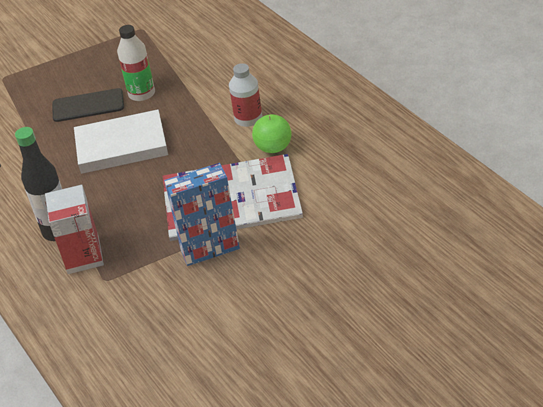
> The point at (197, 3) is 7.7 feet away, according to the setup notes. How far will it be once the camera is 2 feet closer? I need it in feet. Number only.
5.7
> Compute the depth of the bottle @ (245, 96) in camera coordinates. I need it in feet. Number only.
6.4
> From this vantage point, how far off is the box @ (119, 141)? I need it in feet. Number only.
6.5
